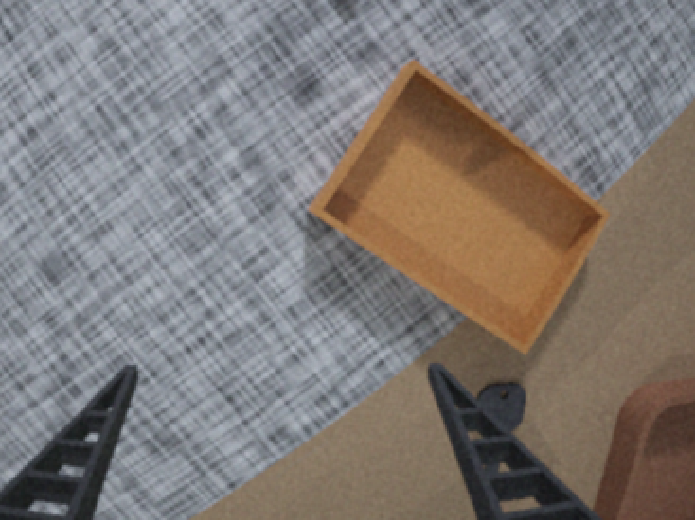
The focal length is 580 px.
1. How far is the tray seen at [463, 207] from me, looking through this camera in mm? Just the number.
211
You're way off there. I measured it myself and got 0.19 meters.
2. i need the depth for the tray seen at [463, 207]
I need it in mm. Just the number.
190
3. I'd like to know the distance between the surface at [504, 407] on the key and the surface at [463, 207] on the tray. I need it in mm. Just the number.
76
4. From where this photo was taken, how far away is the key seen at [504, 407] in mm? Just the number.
204
